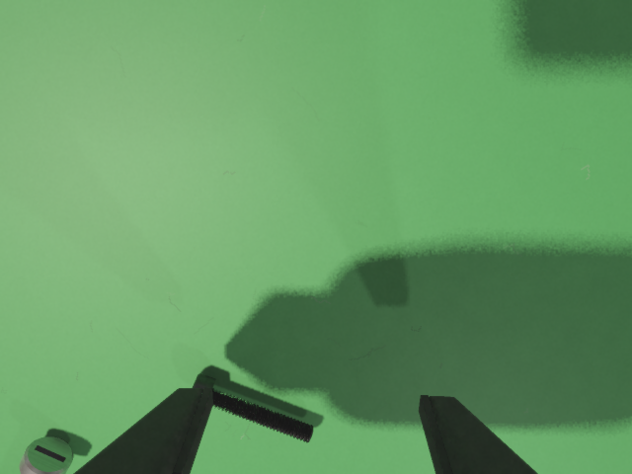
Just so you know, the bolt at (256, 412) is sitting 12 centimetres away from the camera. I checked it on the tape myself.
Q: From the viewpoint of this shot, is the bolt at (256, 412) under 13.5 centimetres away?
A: yes
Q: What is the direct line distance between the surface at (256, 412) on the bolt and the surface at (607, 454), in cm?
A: roughly 10.1 centimetres
